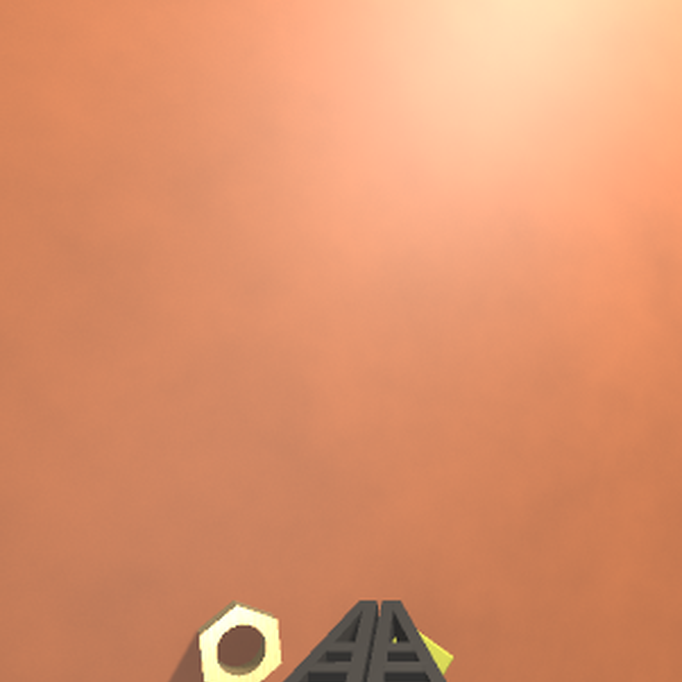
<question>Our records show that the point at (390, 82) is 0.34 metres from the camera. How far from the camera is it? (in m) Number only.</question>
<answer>0.34</answer>
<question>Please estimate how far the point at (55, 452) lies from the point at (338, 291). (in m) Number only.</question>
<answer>0.134</answer>
